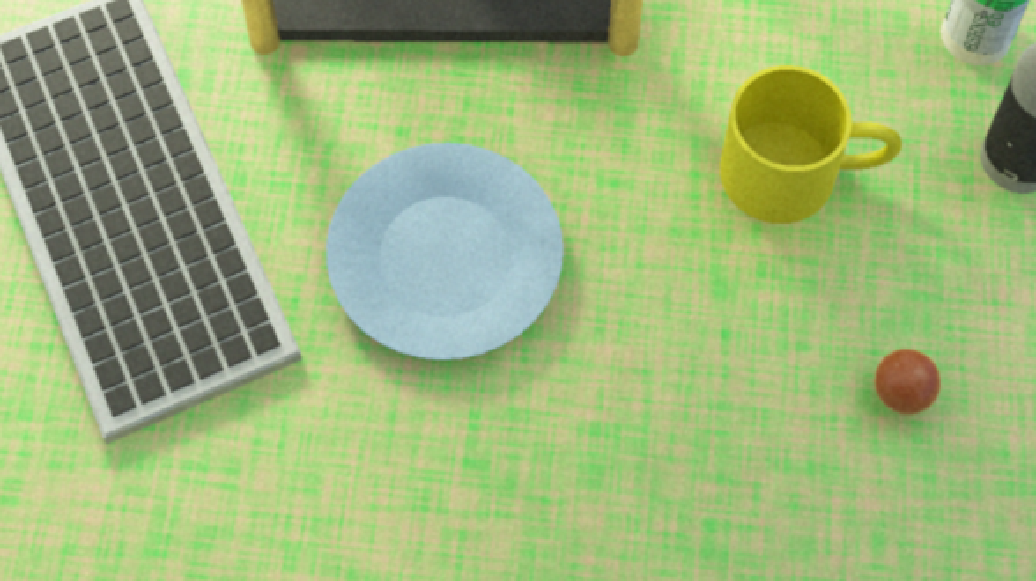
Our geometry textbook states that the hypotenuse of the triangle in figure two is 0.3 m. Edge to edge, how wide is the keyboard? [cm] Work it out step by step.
Depth ≈ 131.3 cm
Edges: (31, 248), (219, 172)
Size in the image = sqrt((219 - 31)^2 + (248 - 172)^2) = 203 px
Focal length ≈ 2040 px
Actual size = depth * size in the image / focal length = 131.3 * 203 / 2040 = 13.1 cm
